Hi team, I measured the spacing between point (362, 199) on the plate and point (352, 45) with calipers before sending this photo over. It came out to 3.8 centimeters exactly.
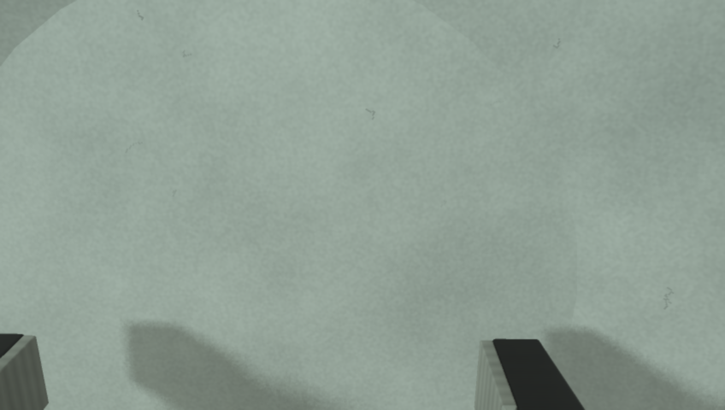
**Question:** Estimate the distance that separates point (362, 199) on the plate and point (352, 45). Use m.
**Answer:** 0.038 m

